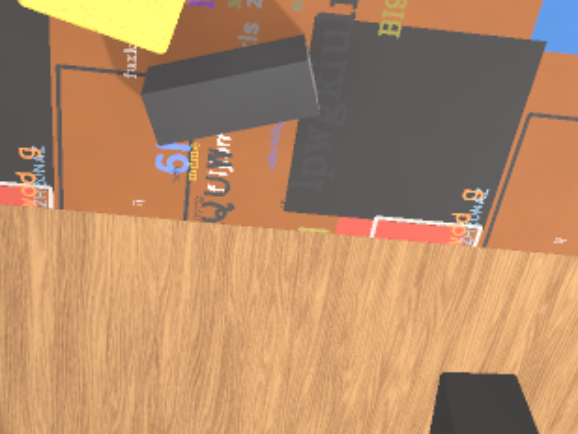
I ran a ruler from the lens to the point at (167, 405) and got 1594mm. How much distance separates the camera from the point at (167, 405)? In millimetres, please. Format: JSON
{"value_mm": 1594}
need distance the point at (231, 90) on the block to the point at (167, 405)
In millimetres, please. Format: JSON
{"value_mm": 1288}
